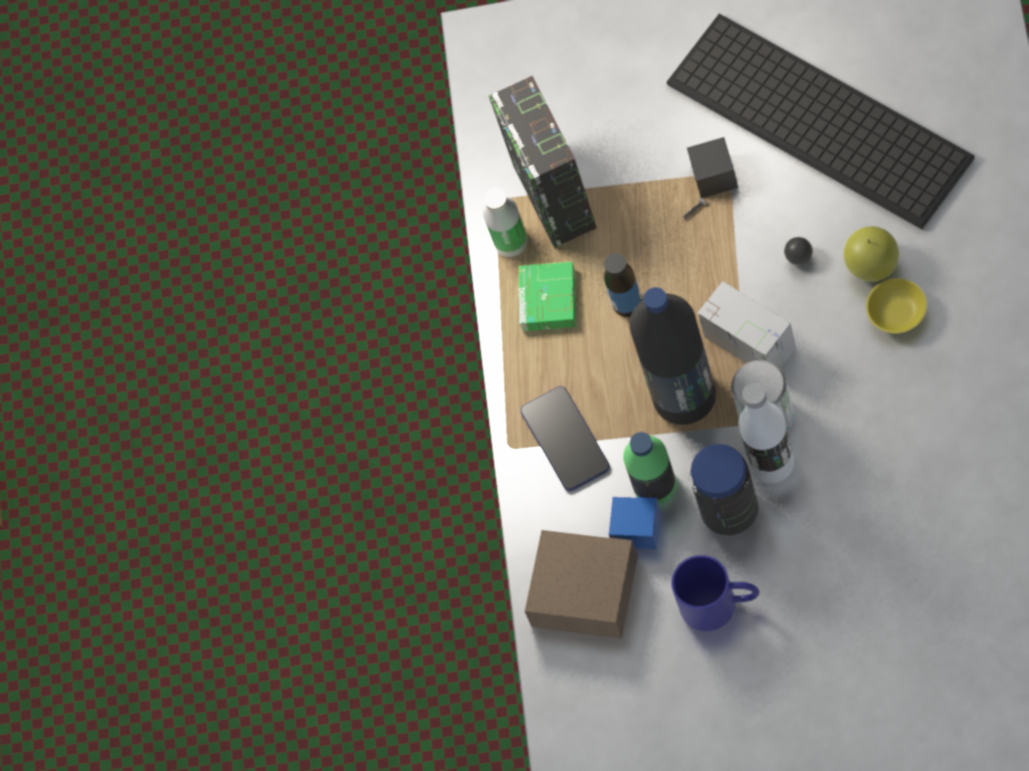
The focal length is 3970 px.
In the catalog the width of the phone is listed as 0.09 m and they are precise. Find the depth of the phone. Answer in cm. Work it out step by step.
Real size ≈ 9.0 cm (given)
Edges: (542, 451), (587, 426)
Size in pixels = √((587 − 542)² + (451 − 426)²) = 51 px
Distance from the camera = focal length × real size ÷ size in pixels = 3970 × 9.0 ÷ 51 = 700.6 cm
